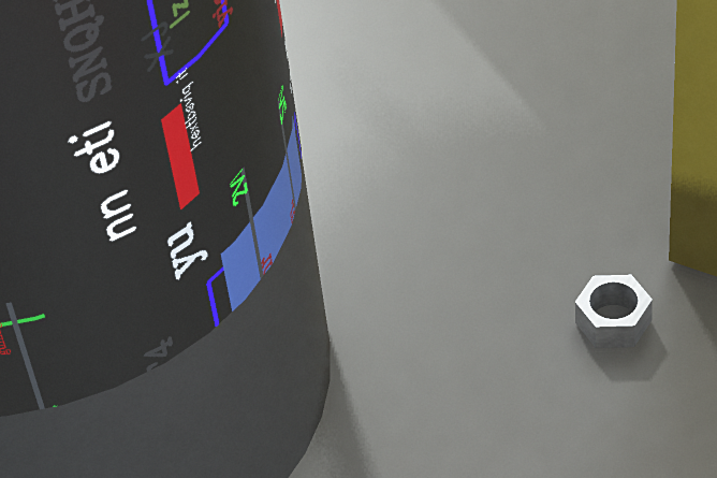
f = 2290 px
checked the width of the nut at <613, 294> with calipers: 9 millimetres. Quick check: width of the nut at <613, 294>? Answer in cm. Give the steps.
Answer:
Actual size ≈ 0.9 cm (as stated)
There's nothing to calculate: the width is 0.9 cm.
